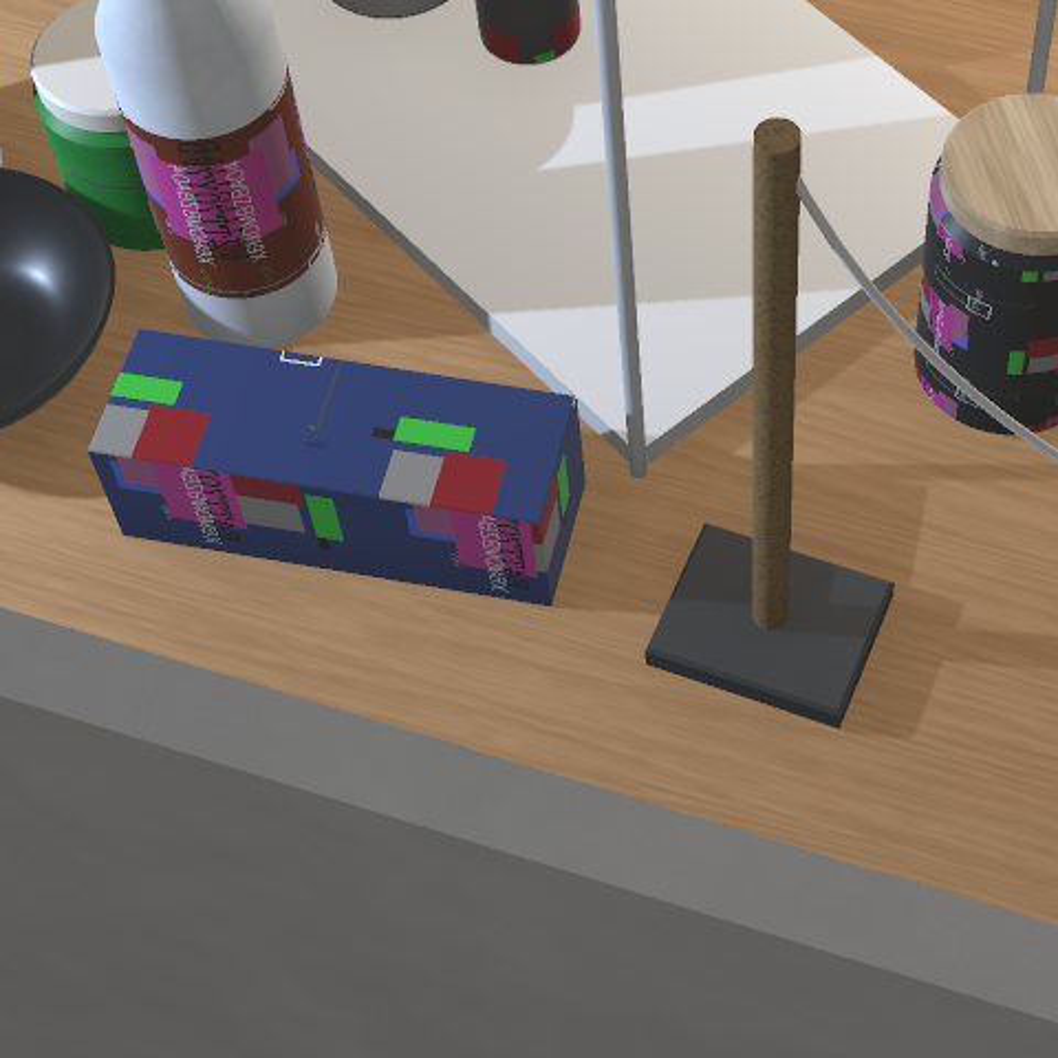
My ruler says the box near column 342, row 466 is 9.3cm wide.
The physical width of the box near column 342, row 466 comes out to 9.3cm.
